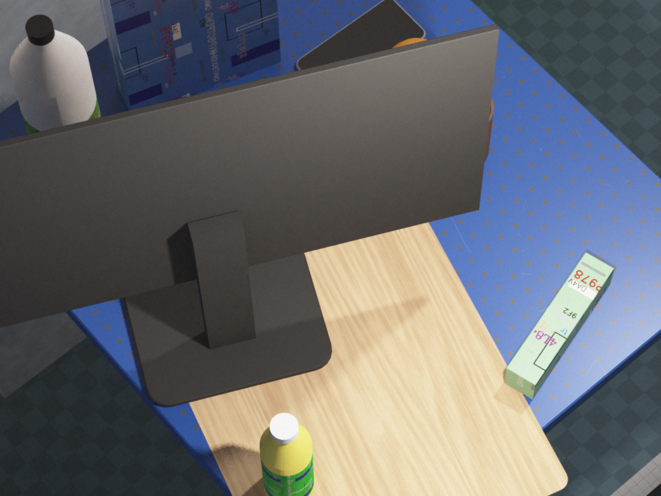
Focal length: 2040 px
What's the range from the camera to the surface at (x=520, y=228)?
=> 2.44 m
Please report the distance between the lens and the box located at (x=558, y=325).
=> 2.33 m
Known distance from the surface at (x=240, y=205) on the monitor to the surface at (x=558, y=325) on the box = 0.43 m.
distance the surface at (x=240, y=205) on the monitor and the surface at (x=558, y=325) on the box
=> 0.43 m
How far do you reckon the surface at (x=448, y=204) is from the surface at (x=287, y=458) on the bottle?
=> 0.34 m
